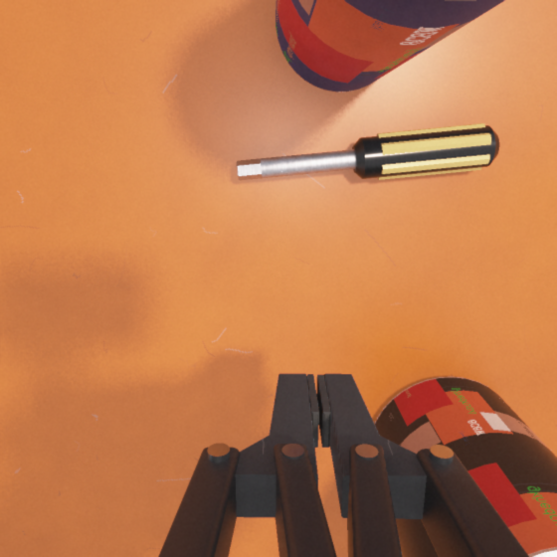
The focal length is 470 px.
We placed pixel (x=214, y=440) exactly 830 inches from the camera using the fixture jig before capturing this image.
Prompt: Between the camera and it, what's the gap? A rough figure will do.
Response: About 9 inches, going by the photo. Is 830 inches a typo?

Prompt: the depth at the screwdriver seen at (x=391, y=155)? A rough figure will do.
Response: ~7 inches.

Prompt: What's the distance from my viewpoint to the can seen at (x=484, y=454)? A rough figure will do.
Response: ~7 inches.

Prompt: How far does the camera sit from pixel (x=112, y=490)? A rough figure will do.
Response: ~10 inches.

